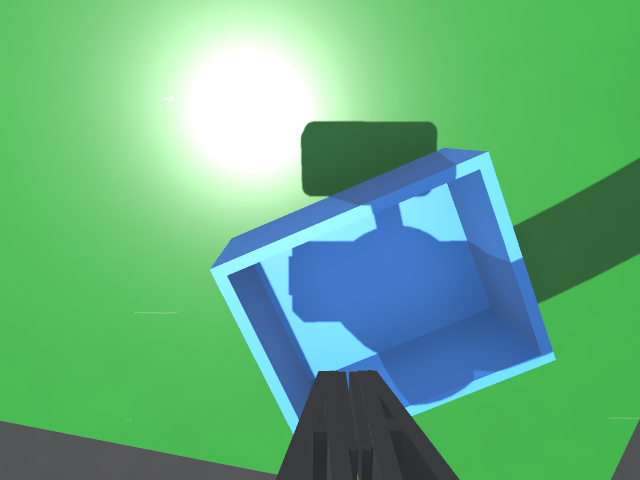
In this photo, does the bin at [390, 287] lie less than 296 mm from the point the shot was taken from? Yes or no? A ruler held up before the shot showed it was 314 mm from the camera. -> no
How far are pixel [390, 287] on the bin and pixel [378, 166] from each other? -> 86 mm
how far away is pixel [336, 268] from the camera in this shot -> 309 mm
